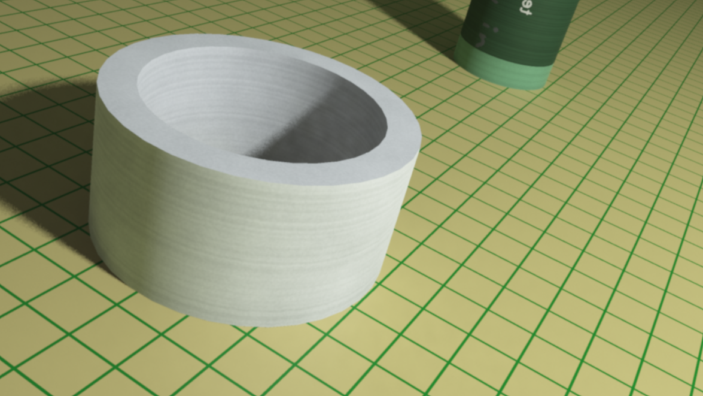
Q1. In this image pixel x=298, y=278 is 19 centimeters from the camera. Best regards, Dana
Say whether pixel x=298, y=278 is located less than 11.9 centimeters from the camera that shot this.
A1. Nope.

